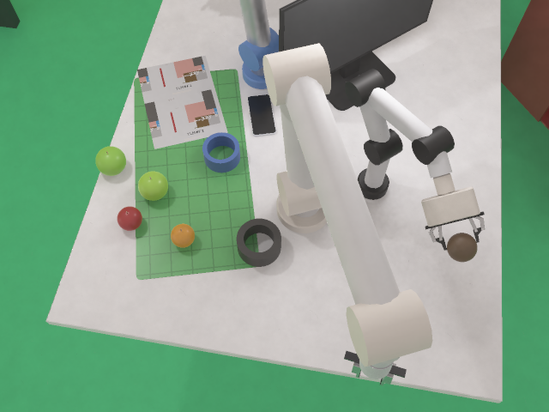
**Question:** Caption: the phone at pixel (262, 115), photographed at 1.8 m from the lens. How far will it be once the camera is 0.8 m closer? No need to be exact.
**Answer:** 1 m

